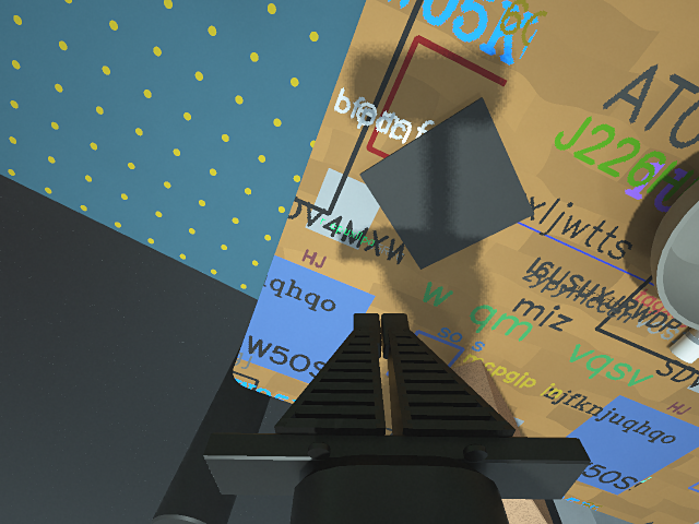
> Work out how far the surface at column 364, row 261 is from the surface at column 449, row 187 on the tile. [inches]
The 3D distance between the surface at column 449, row 187 on the tile and the surface at column 364, row 261 comes to 2.9 in.
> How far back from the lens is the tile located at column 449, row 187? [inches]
In camera coordinates, the tile located at column 449, row 187 has a depth of 8.1 in.
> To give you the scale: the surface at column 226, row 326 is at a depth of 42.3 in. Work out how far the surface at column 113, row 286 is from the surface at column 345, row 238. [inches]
As the crow flies, the surface at column 113, row 286 to the surface at column 345, row 238 is 42.5 in.
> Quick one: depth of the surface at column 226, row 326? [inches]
Measured from the camera, the surface at column 226, row 326 is 42.3 in away.
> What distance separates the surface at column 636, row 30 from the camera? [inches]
Seen from the camera, the surface at column 636, row 30 lies at a depth of 6 in.
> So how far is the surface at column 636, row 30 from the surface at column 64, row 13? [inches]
Taking depth into account, the surface at column 636, row 30 and the surface at column 64, row 13 are 10.5 in apart.
